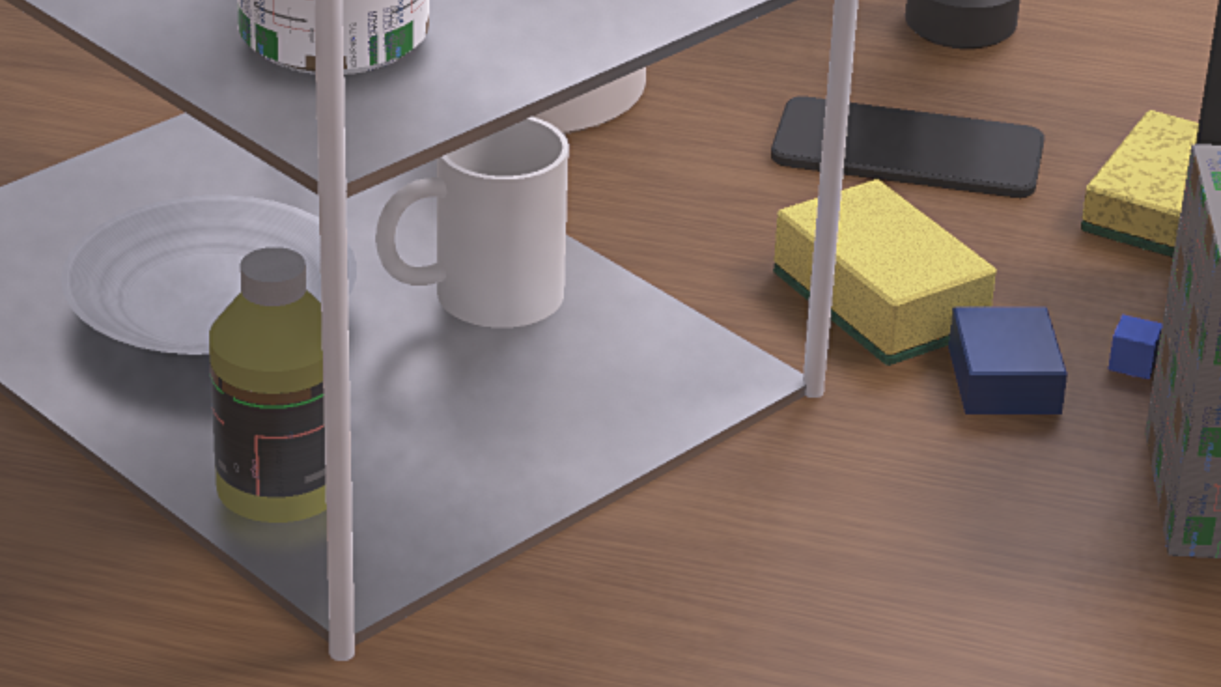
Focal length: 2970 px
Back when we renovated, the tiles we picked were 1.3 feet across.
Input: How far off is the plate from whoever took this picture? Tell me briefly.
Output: Estimated at 5.2 feet.
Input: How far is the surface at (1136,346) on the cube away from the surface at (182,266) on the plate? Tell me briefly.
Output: About 1.6 feet apart.
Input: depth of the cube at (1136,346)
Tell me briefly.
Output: Looks like 5 feet.
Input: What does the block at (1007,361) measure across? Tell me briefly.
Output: I'd put it at 0.2 feet.
